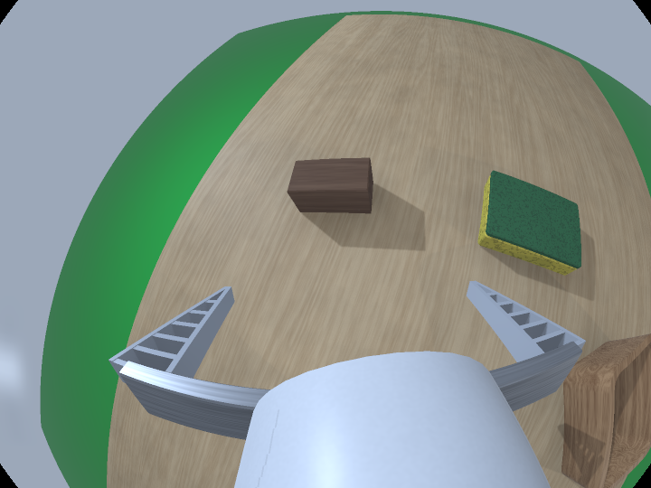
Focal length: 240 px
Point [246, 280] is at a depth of 245 millimeters.
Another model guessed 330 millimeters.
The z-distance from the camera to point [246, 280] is 245 millimeters.
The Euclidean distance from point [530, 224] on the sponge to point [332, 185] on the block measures 189 millimeters.
